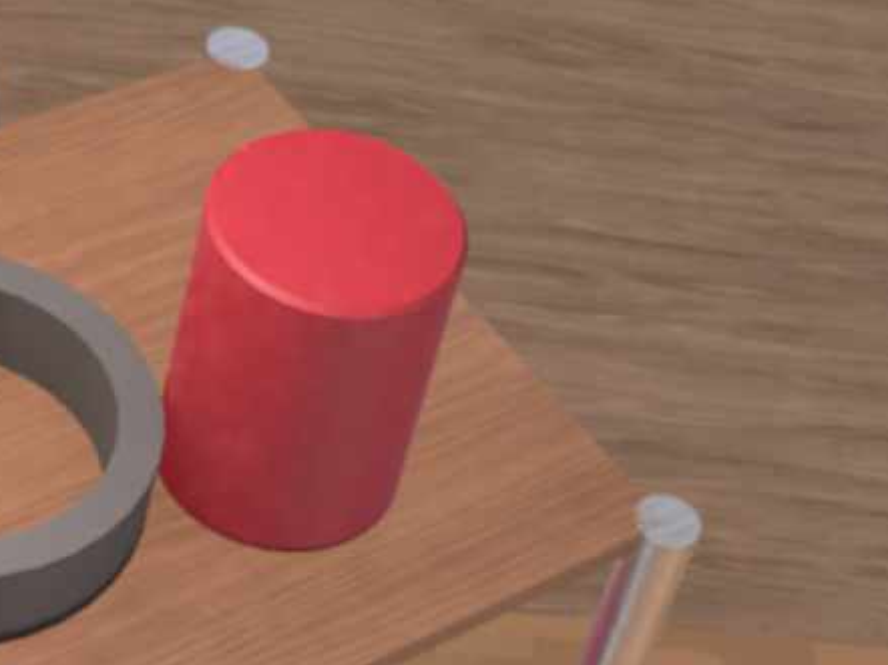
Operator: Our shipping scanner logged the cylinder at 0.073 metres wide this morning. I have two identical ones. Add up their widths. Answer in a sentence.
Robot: It works out to 0.146 metres.
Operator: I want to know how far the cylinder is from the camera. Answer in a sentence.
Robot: It's 0.916 metres away.
